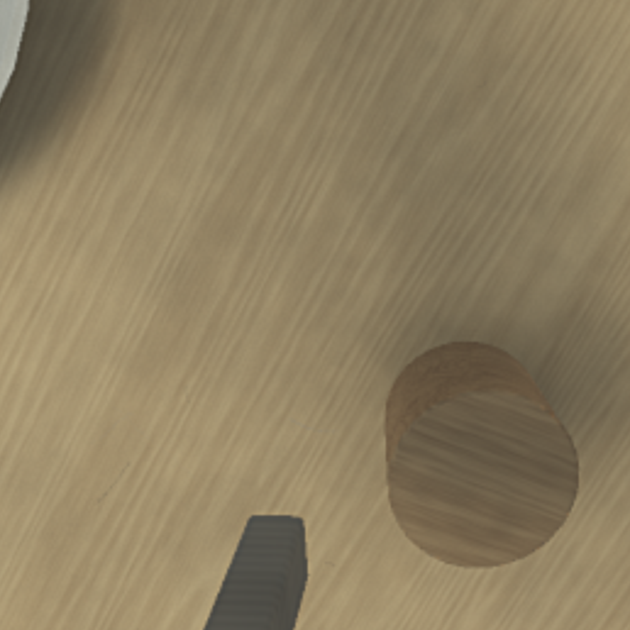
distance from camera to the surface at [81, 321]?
Maybe 29 cm.
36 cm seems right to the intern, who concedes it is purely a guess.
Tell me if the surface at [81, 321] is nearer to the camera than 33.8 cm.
Yes
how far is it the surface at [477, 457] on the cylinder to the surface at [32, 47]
About 18.7 cm.
